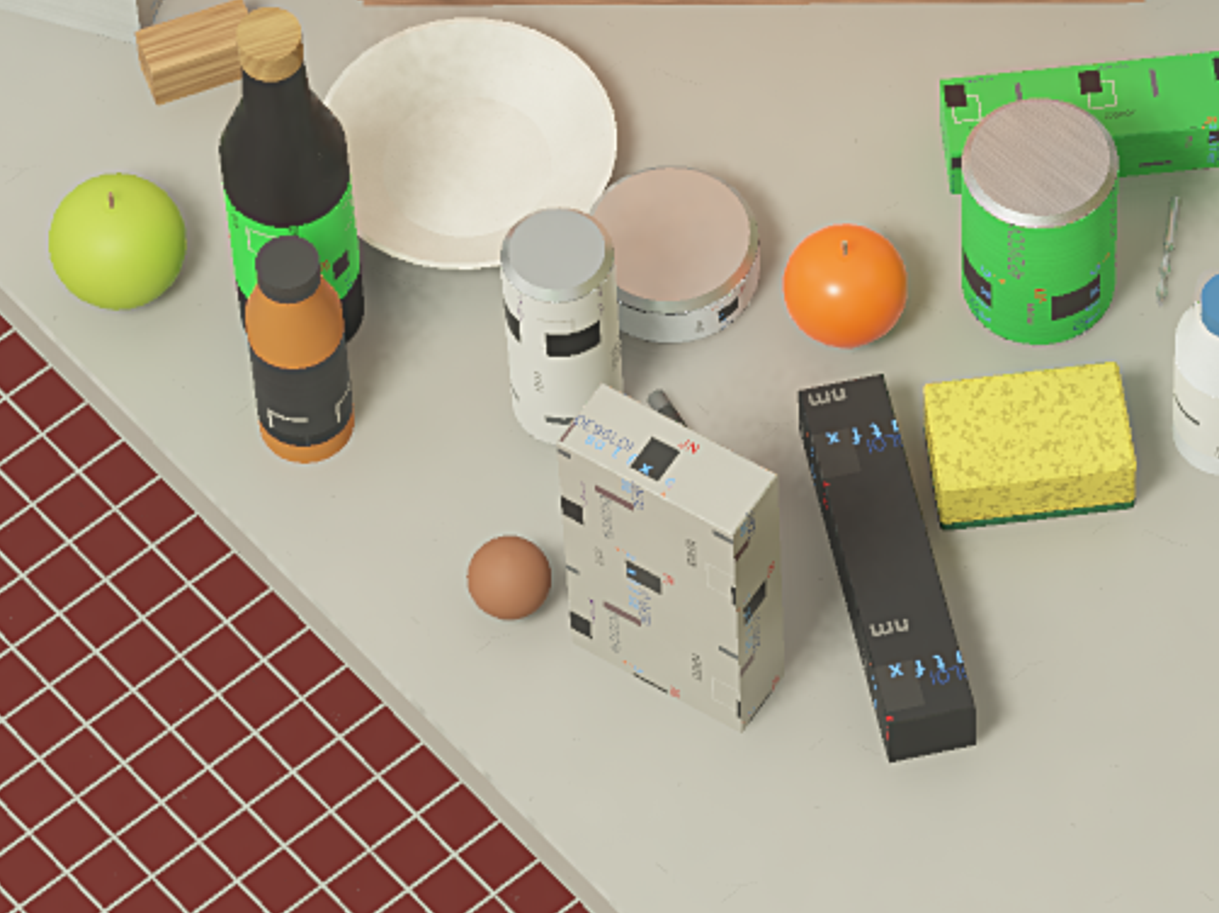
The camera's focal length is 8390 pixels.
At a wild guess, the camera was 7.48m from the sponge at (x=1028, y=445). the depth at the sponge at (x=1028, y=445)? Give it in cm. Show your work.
True size ≈ 9.6 cm
Edges: (928, 458), (1130, 434)
Apparent size = √((1130 − 928)² + (458 − 434)²) = 203 px
Depth = focal length × true size ÷ apparent size = 8390 × 9.6 ÷ 203 = 396.8 cm
